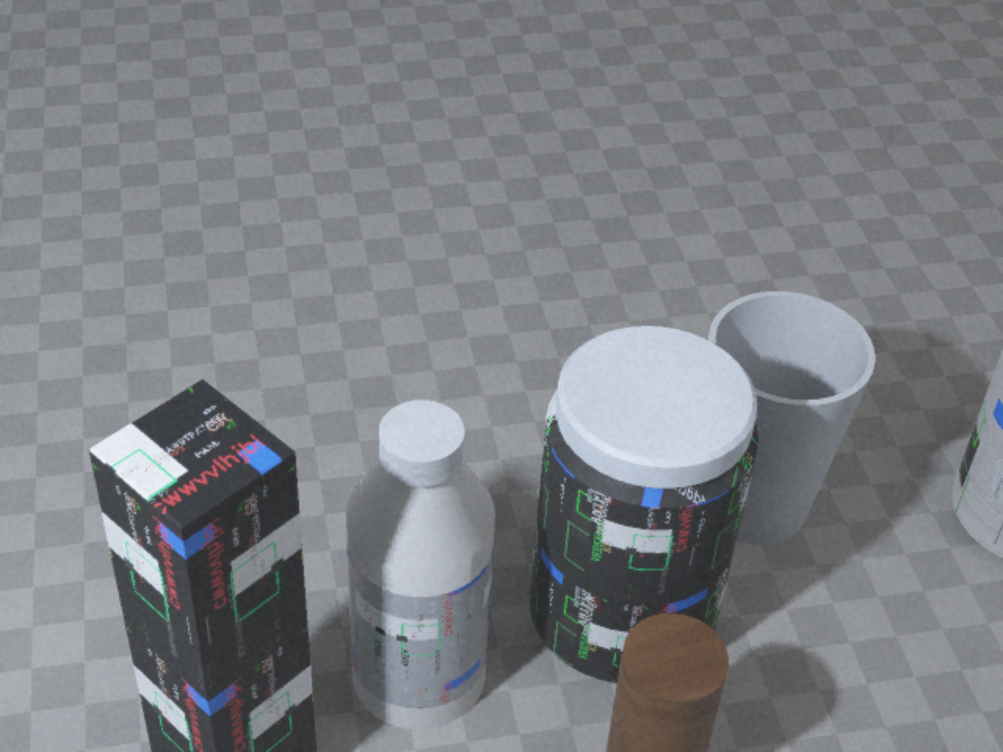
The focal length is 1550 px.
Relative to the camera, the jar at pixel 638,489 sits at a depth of 562 mm.
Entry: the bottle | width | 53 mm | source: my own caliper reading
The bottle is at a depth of 558 mm.
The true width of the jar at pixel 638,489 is 79 mm.
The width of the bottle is 53 mm.
